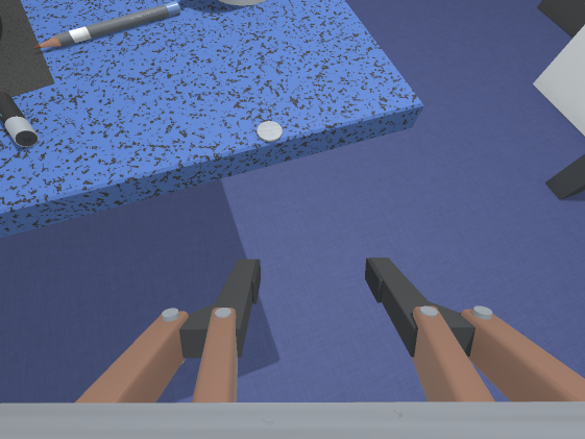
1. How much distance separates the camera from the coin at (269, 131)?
about 242 mm
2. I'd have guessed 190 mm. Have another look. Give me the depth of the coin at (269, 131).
about 242 mm
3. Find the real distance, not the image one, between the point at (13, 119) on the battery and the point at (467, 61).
about 1738 mm
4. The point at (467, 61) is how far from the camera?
about 1477 mm
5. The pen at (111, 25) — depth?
about 282 mm
